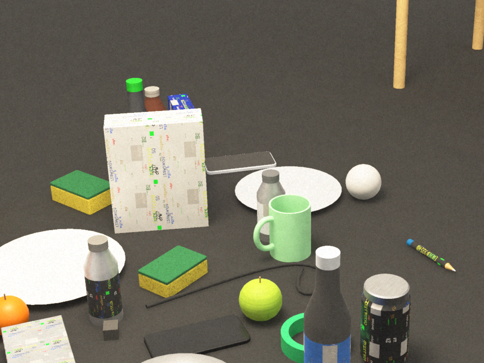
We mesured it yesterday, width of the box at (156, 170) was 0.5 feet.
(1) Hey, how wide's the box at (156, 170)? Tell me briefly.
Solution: 0.5 feet wide.
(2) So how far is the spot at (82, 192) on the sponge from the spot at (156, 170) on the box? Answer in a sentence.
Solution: It comes to 0.6 feet.
